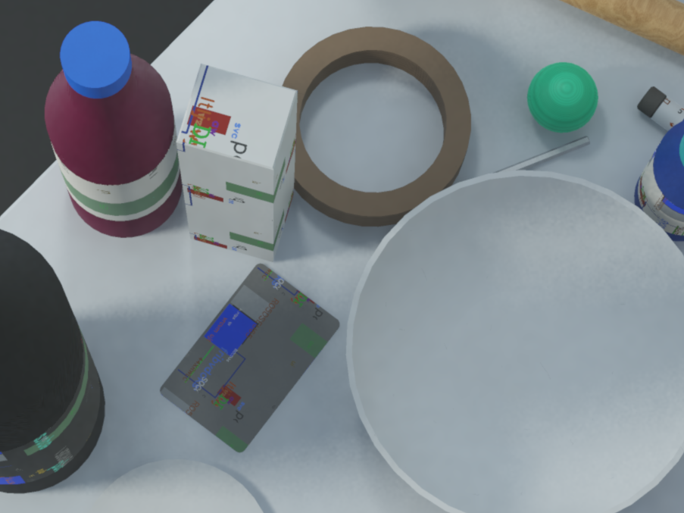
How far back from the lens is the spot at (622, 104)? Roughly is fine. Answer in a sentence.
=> Along the camera's viewing axis, the spot at (622, 104) is 52 in out.
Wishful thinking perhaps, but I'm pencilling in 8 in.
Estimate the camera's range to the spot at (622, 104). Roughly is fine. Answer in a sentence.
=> The distance from the camera to the spot at (622, 104) is 52 in.
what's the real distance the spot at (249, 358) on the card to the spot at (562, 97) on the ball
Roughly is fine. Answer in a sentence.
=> The spot at (249, 358) on the card and the spot at (562, 97) on the ball are 8 in apart.
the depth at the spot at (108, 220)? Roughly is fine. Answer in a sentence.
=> The depth of the spot at (108, 220) is 50 in.
